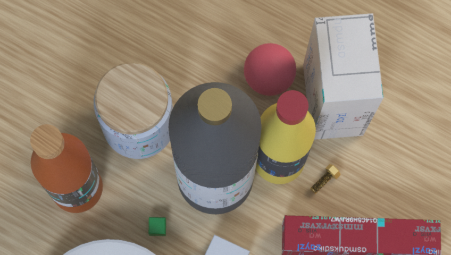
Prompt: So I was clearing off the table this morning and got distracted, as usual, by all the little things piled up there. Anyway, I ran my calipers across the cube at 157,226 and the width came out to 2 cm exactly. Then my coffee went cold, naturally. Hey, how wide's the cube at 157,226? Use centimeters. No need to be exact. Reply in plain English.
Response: Based on your figure, 2 cm.

